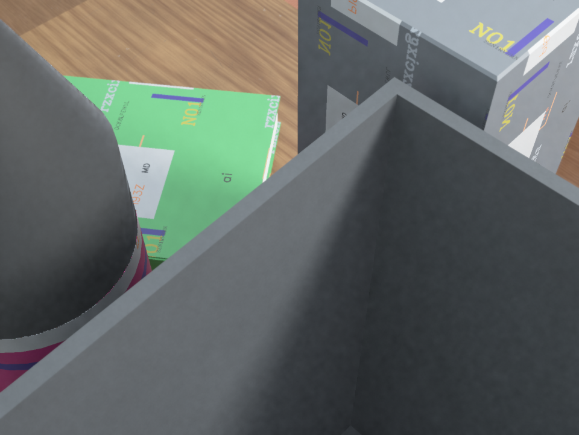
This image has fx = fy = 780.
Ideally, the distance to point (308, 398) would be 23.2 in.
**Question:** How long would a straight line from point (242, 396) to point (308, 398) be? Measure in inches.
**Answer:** 2.4 in

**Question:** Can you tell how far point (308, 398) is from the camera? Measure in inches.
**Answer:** 11.7 in

